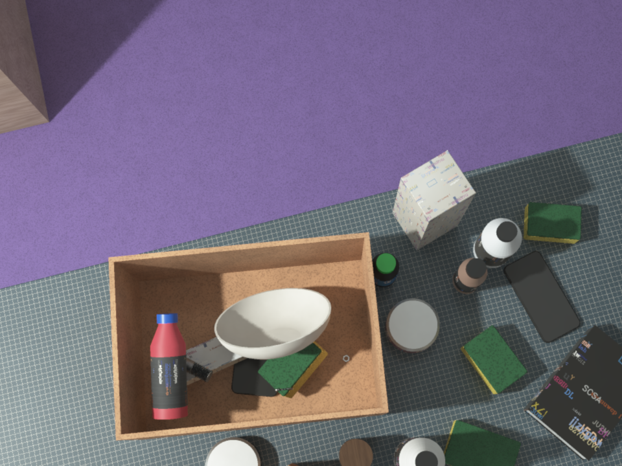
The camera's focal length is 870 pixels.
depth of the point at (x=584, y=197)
1.45 m
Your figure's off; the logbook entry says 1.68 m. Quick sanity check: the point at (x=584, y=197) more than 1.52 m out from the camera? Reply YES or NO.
YES
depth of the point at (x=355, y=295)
1.65 m
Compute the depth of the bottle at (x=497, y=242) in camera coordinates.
1.53 m
